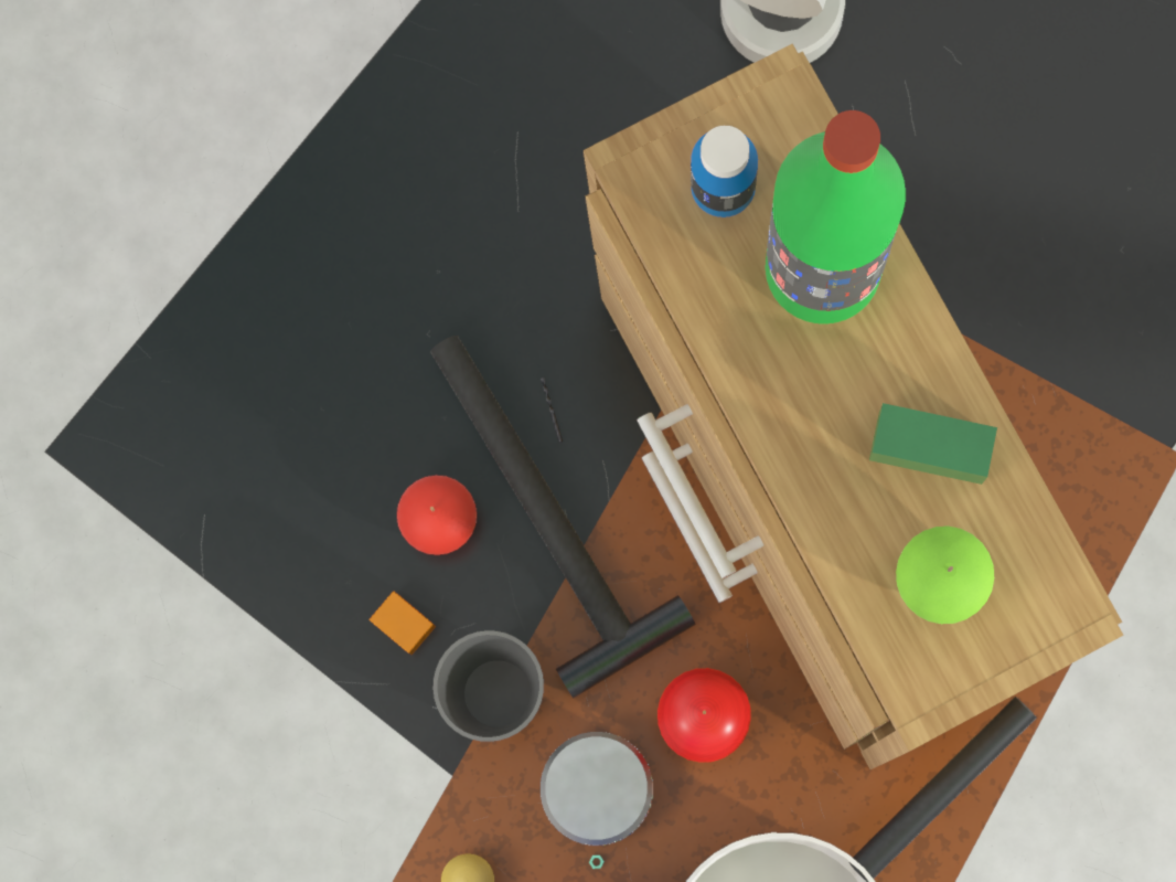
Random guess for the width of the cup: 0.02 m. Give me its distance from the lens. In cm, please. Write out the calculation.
True size ≈ 8.2 cm
Edge pixels: (449, 725), (527, 647)
Apparent size = √((527 - 449)² + (725 - 647)²) = 110 px
Focal length ≈ 2520 px
Distance = focal length · true size / apparent size = 2520 · 8.2 / 110 = 187.9 cm
